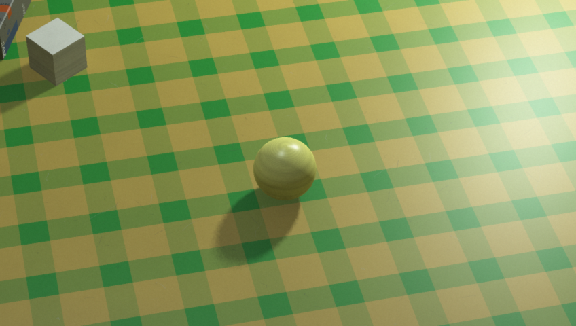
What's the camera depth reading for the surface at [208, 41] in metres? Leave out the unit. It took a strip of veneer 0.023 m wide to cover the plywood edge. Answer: 1.036
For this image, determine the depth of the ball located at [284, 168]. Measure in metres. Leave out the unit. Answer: 0.898
